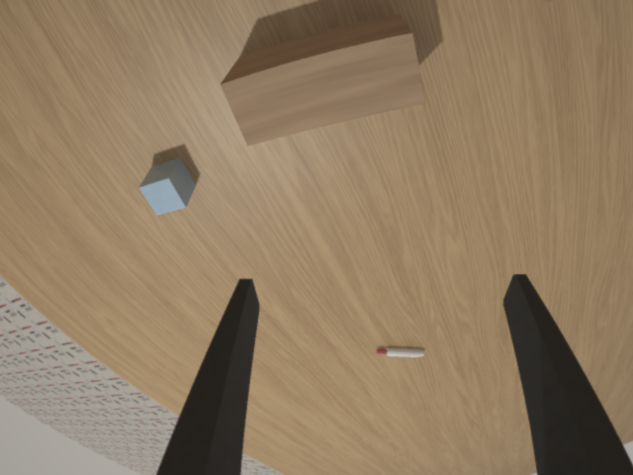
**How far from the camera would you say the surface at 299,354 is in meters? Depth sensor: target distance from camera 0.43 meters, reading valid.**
0.43

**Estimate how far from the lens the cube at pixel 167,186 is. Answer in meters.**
0.252

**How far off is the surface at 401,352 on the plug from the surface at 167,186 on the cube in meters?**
0.288

